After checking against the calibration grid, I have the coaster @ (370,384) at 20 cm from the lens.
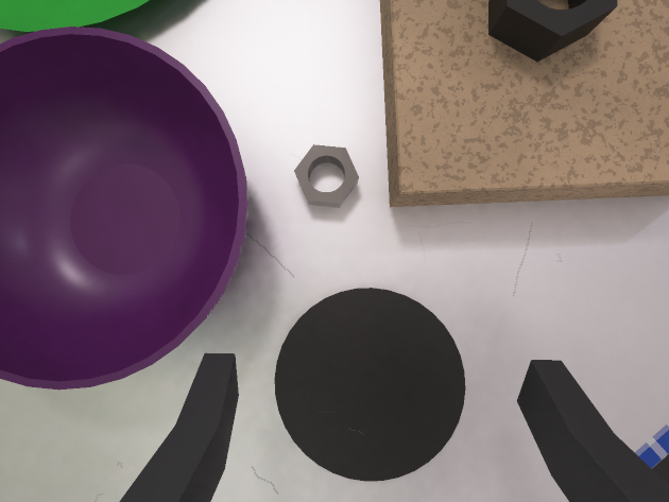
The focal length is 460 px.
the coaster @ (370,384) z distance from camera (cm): 20
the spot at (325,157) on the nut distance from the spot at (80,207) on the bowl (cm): 11.3
